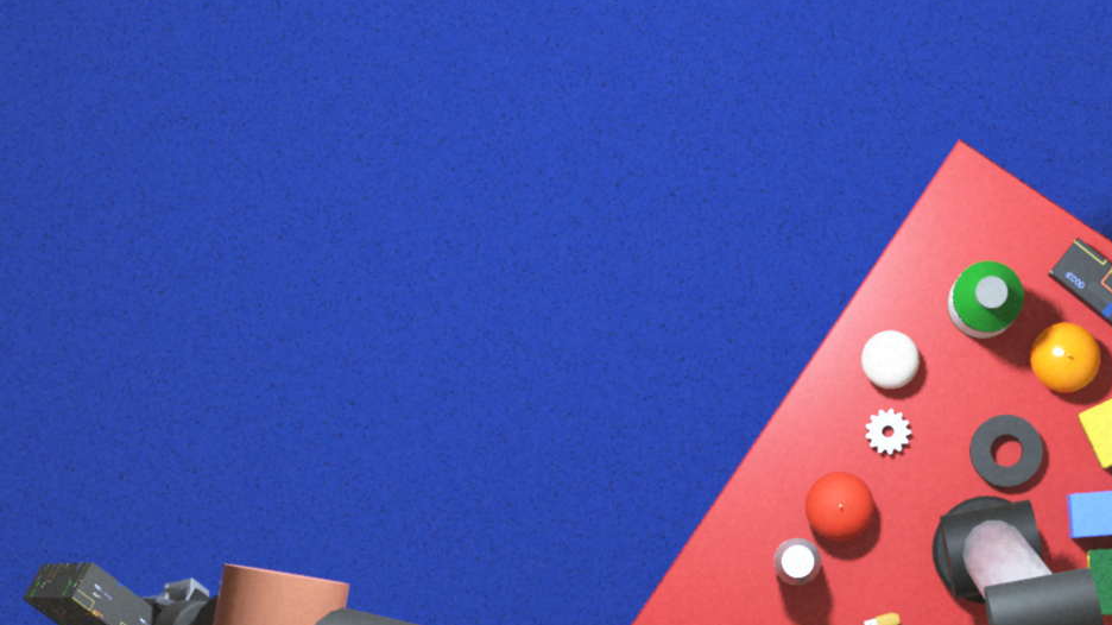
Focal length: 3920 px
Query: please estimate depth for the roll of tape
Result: around 3.86 m
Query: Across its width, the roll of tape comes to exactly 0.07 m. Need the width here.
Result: 0.07 m
